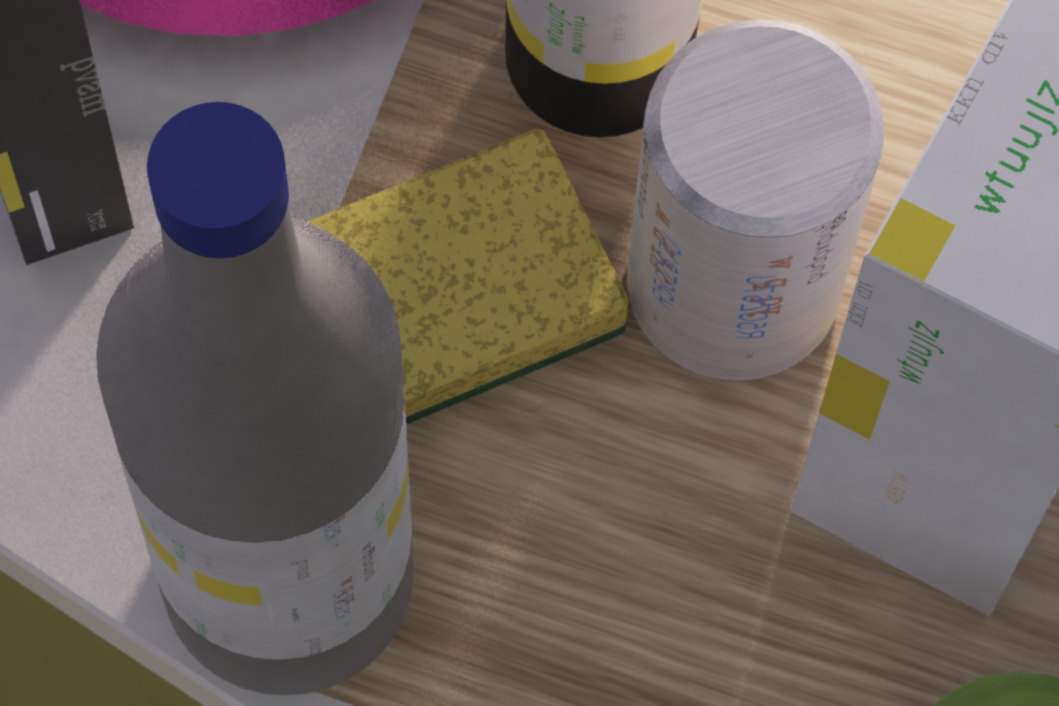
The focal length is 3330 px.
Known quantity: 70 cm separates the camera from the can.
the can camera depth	70 cm.
